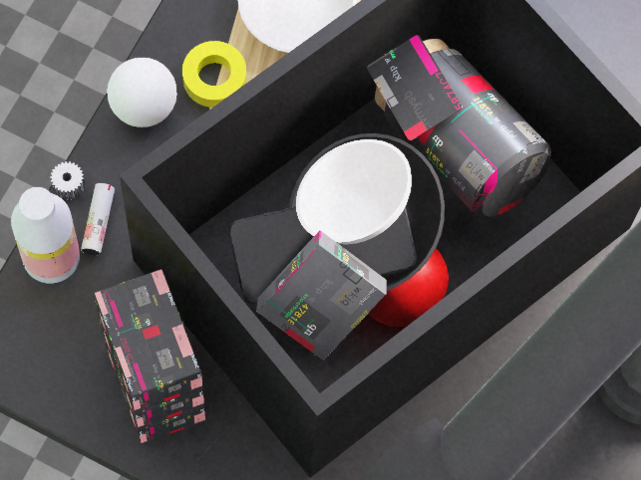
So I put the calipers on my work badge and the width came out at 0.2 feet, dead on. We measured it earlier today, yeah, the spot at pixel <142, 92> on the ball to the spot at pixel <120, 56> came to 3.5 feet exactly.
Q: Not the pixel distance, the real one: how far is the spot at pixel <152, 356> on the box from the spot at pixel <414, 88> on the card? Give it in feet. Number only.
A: 1.1
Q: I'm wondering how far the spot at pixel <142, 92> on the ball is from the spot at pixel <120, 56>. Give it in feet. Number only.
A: 3.5
